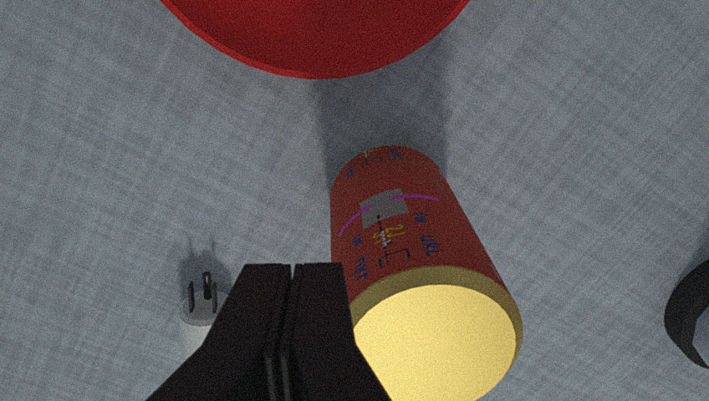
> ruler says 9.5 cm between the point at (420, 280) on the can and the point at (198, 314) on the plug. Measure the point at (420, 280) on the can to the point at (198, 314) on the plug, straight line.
The 3D distance between the point at (420, 280) on the can and the point at (198, 314) on the plug comes to 9.5 cm.
